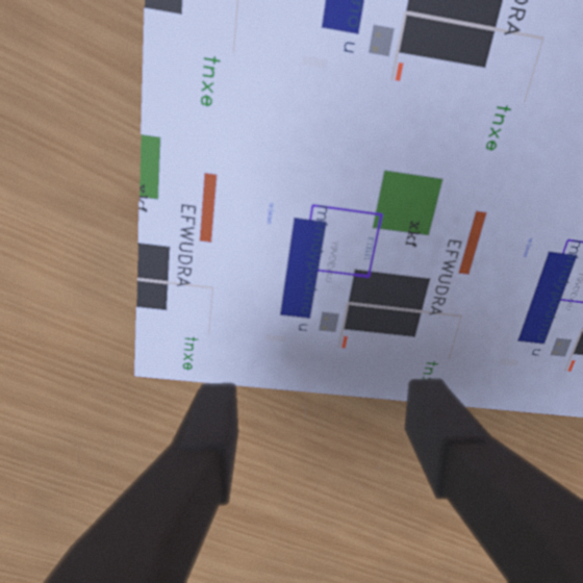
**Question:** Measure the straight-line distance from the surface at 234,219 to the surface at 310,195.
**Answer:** 26 mm

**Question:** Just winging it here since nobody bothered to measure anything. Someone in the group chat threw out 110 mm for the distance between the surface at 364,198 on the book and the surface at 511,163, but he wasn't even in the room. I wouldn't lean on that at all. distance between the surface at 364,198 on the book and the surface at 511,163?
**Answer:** Close to 49 mm.

